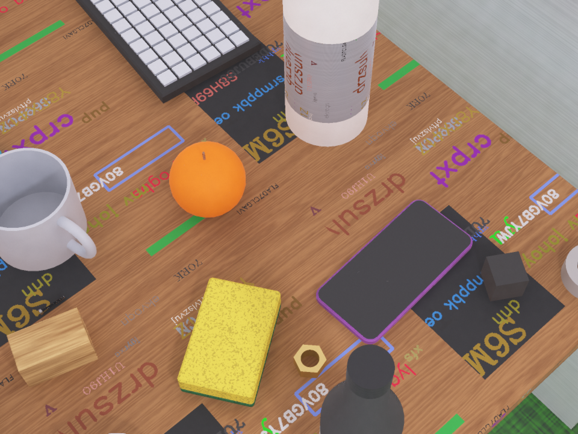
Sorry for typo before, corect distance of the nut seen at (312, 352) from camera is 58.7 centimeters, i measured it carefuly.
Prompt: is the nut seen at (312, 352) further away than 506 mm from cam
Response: yes

